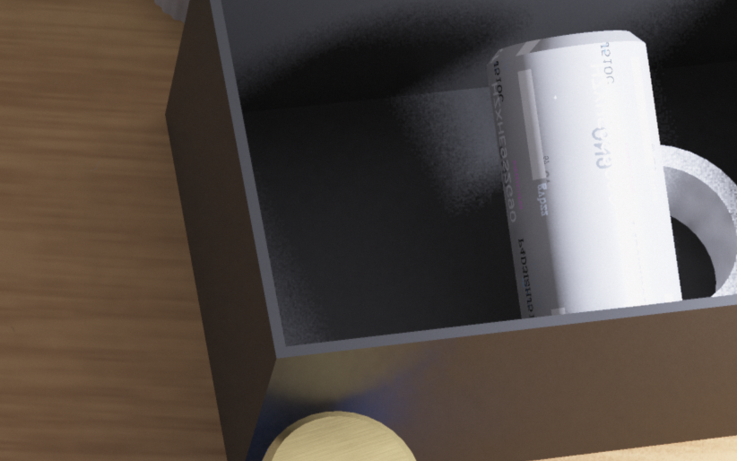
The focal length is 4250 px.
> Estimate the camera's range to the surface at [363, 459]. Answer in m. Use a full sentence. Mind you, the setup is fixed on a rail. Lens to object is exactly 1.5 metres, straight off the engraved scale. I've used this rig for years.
The z-distance from the camera to the surface at [363, 459] is 1.5 metres.
